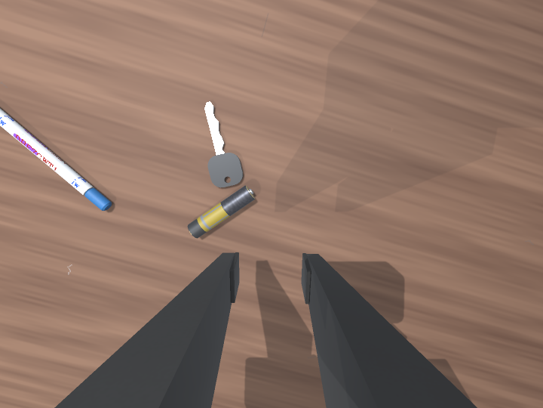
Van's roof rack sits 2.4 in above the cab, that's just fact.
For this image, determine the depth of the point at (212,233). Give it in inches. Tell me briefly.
About 6.7 in from the camera.
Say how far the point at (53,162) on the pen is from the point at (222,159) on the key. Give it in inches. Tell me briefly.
Looks like 3.9 in.
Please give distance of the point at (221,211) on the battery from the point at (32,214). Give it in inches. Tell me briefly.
Somewhere around 4.8 in.
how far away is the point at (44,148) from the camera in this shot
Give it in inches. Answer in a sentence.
That's 6.1 in.
